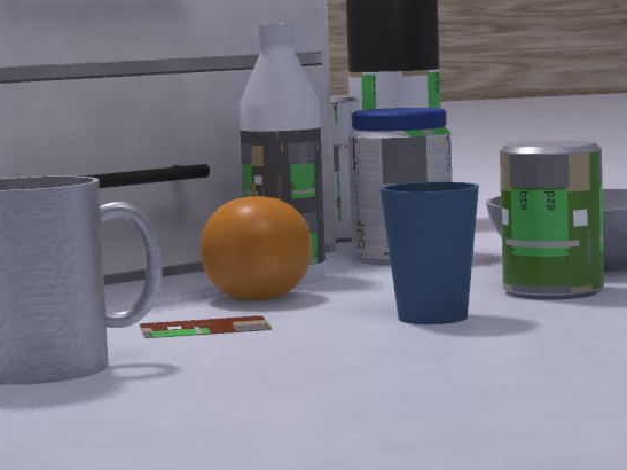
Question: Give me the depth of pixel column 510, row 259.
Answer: approx. 122.1 centimetres

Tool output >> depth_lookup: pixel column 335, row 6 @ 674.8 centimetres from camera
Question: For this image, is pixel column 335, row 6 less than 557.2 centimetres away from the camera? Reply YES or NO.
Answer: NO

